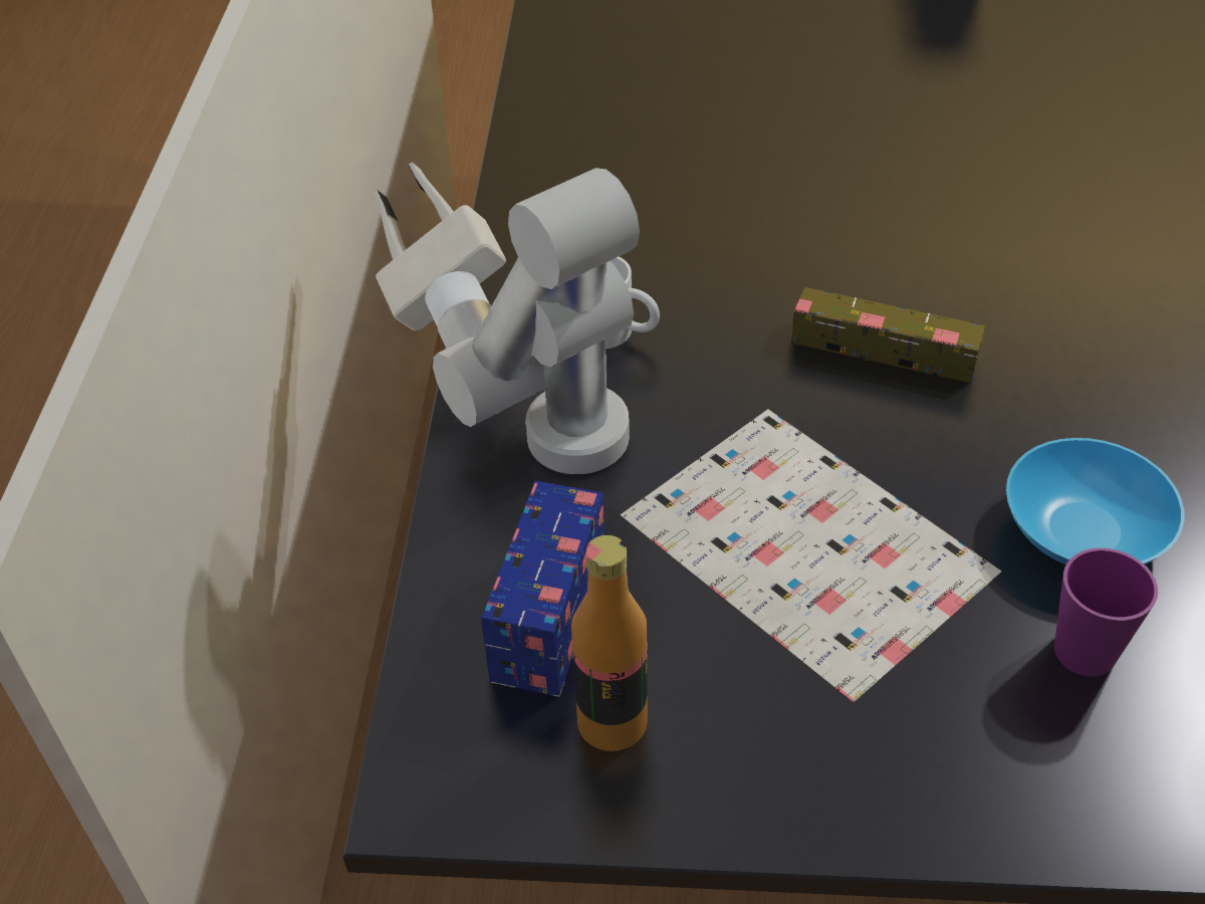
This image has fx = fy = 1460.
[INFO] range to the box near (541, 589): 124cm.
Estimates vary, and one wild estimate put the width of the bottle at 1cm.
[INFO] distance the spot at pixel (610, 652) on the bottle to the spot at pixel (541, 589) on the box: 12cm.
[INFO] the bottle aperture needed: 6cm.
